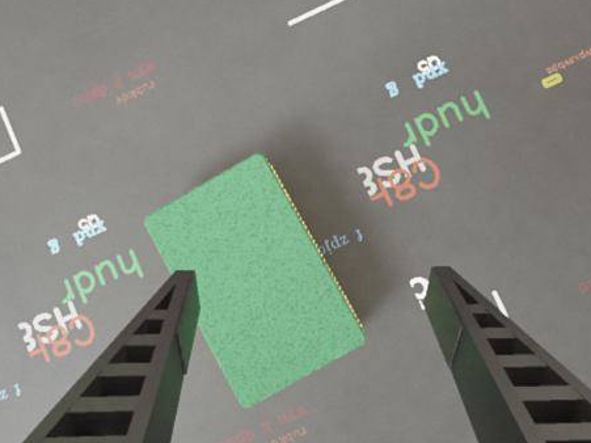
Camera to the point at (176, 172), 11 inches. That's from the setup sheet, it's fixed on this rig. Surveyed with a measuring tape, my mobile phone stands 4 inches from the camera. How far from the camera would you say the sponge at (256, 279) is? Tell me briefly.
The camera sees the sponge at (256, 279) at a depth of 9.2 inches.

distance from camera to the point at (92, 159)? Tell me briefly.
The z-distance from the camera to the point at (92, 159) is 11.2 inches.

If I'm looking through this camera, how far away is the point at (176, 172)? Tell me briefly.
The camera is separated from the point at (176, 172) by 11 inches.

